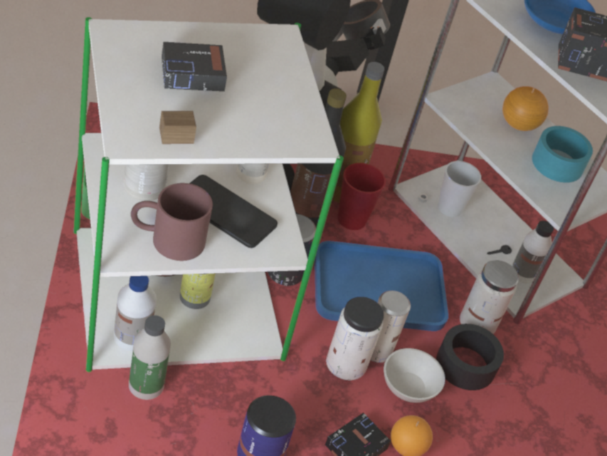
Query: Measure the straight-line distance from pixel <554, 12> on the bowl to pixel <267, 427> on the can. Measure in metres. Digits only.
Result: 0.83
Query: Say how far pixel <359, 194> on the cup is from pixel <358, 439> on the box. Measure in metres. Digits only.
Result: 0.47
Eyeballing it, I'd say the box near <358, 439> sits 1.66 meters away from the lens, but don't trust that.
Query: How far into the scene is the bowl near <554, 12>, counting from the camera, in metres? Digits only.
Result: 1.87
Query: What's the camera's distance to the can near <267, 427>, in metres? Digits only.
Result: 1.64
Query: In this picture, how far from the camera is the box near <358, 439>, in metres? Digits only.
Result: 1.76
